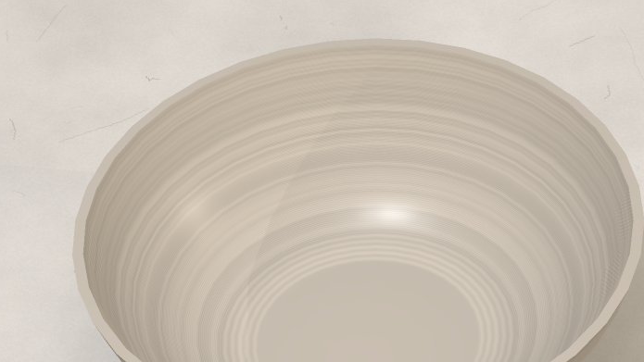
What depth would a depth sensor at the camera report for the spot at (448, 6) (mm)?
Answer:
852
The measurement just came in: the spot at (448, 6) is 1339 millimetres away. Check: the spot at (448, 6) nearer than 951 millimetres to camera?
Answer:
No
